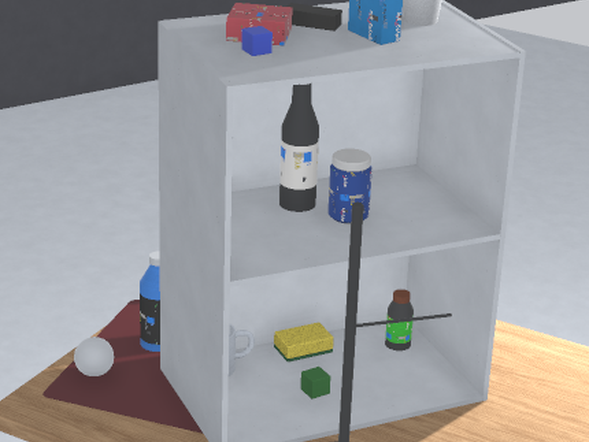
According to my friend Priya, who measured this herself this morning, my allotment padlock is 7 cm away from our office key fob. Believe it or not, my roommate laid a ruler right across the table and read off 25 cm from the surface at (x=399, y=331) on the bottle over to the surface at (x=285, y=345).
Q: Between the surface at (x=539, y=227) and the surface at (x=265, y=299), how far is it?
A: 338 cm
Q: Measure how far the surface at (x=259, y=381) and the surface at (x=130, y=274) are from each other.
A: 283 cm
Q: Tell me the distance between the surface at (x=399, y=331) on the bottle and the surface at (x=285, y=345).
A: 25 cm
